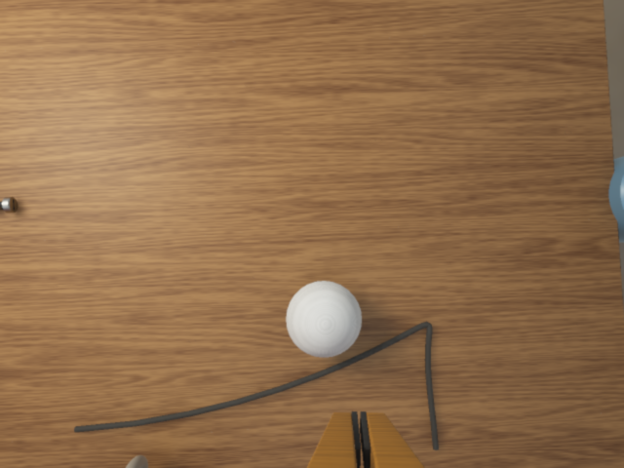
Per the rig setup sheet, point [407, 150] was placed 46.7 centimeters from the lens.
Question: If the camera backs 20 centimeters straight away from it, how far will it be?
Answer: 66.7 centimeters

